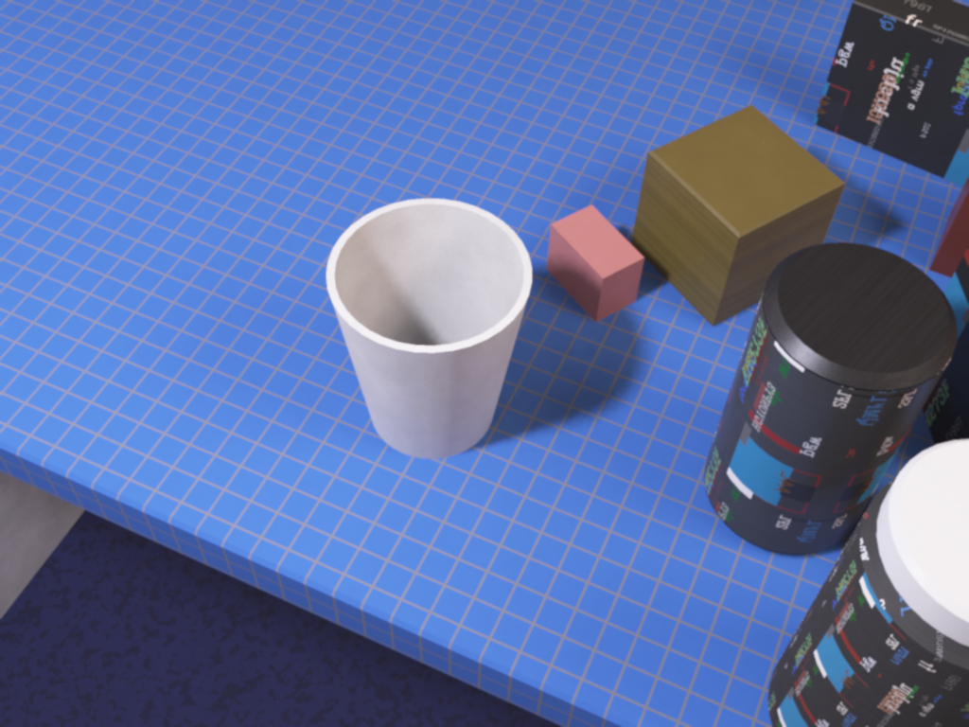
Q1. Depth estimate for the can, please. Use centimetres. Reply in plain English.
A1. The camera is separated from the can by 38 centimeters.

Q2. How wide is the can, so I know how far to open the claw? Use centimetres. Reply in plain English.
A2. The span of the can from edge to edge is 6.5 centimeters.

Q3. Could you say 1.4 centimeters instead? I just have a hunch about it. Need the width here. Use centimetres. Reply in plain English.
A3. Measured across, the can comes to 6.5 centimeters.

